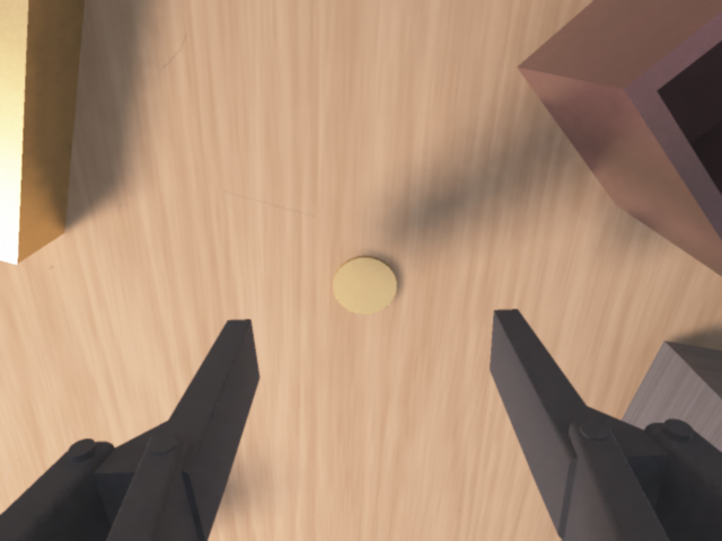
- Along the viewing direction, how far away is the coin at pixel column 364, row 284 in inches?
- Roughly 6.9 in
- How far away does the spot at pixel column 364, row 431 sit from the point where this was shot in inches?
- Roughly 8.2 in
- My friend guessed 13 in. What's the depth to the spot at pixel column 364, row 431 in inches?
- Roughly 8.2 in
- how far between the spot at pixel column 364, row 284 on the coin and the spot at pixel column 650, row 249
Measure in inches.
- Roughly 3.9 in
